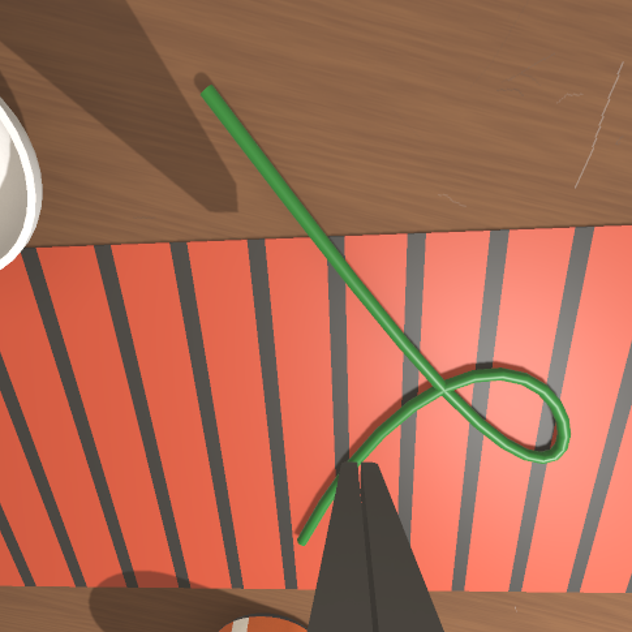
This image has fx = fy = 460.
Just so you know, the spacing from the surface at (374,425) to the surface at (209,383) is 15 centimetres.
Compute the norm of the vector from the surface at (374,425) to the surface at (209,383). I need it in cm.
Using the given value, 15 centimetres.
